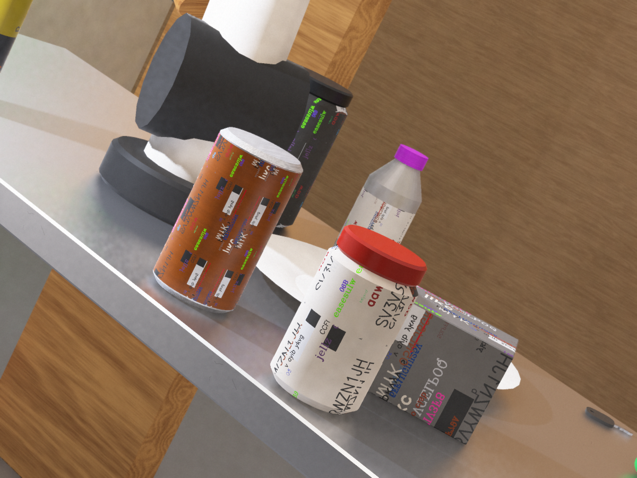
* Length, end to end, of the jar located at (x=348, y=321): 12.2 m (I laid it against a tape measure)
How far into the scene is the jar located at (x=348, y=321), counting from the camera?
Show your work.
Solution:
12.2 m can't be right, so I'll go by the picture.
Real size ≈ 12.2 cm
Opposite edges: (305, 402), (390, 239)
Size in pixels = √((390 − 305)² + (402 − 239)²) = 184 px
Focal length ≈ 1460 px
Distance from the camera = focal length × real size ÷ size in pixels = 1460 × 12.2 ÷ 184 = 96.8 cm
